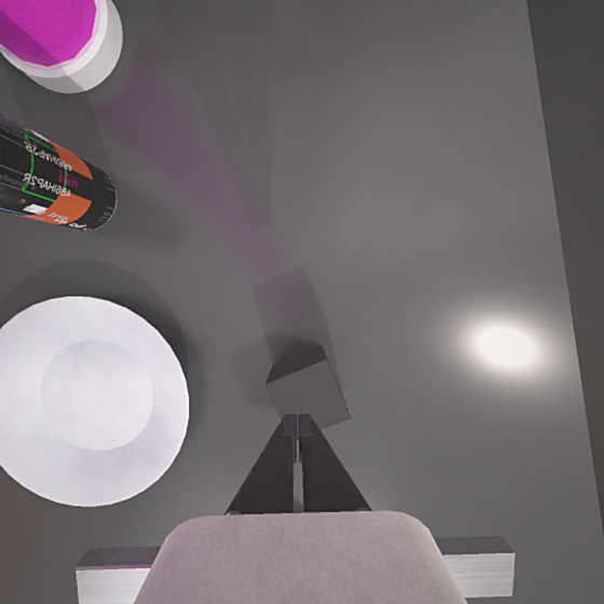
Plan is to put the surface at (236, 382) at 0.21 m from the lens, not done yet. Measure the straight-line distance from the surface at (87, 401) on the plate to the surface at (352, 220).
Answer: 0.271 m
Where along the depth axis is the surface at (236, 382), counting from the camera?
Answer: 0.24 m
